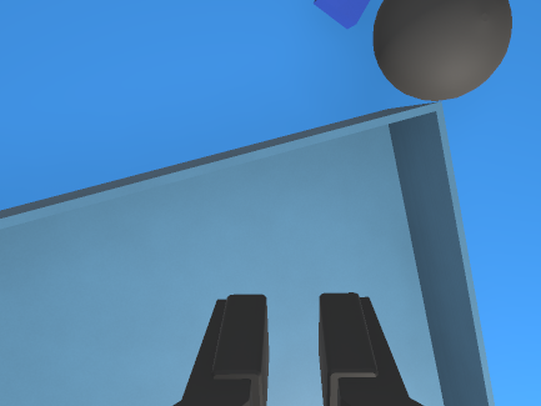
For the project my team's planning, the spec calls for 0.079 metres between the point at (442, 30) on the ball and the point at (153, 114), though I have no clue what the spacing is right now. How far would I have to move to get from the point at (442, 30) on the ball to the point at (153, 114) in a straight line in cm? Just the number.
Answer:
12.2
